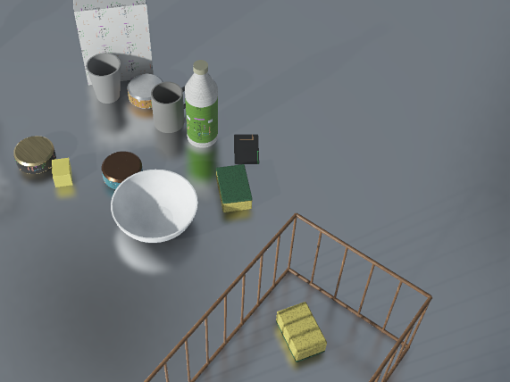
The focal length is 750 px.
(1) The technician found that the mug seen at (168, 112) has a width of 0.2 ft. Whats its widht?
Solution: 0.2 ft.
